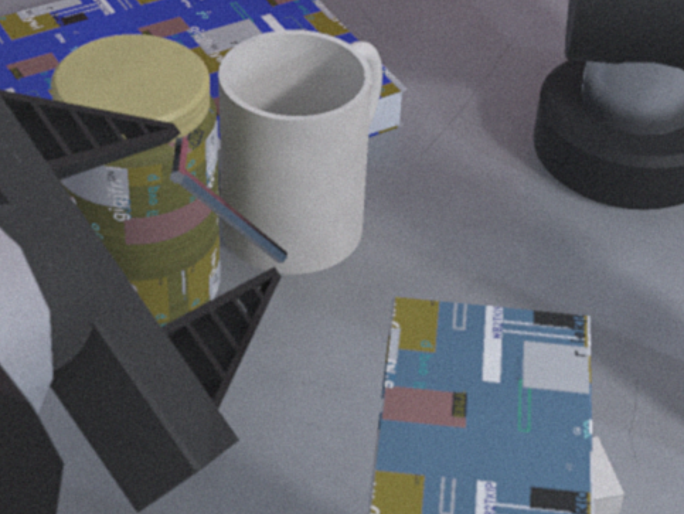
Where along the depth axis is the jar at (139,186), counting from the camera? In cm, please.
About 64.5 cm.

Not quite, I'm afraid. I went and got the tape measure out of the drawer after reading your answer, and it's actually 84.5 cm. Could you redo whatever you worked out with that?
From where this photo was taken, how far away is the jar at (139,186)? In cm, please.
84.5 cm.

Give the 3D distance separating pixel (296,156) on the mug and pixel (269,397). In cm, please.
About 14.1 cm.

